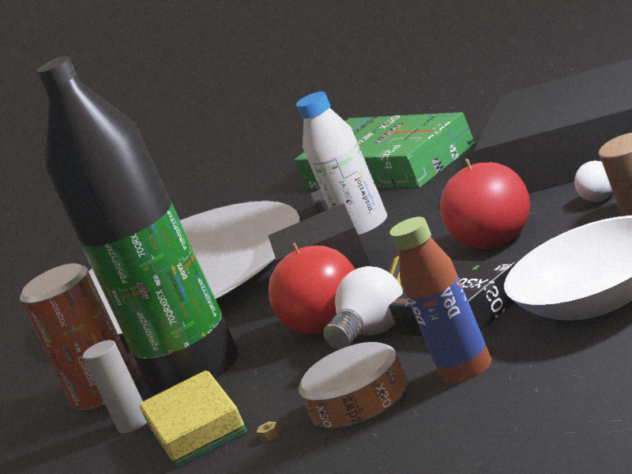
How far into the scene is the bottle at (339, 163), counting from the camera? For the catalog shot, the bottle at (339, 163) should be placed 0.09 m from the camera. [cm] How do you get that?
True size ~ 4.9 cm
Opposite edges: (313, 173), (361, 153)
Size in the image = sqrt((361 - 313)**2 + (173 - 153)**2) = 52 px
Focal length ~ 2300 px
Distance = focal length * true size / size in the image = 2300 * 4.9 / 52 = 216.7 cm
